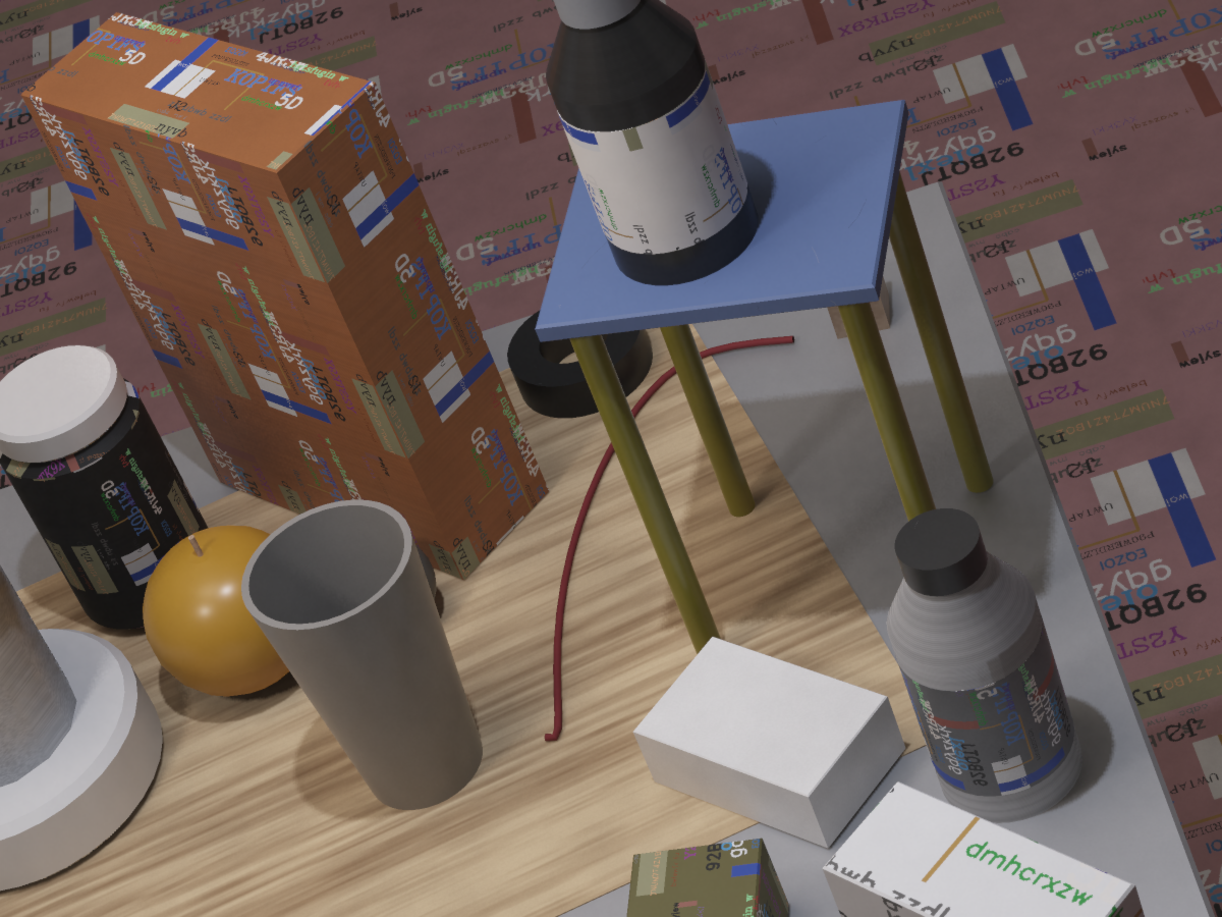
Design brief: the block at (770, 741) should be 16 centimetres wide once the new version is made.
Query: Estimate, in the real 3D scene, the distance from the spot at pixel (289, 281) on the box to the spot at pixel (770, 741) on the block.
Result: About 27 centimetres
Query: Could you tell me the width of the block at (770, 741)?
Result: About 6 centimetres
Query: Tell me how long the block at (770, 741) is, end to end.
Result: About 9 centimetres
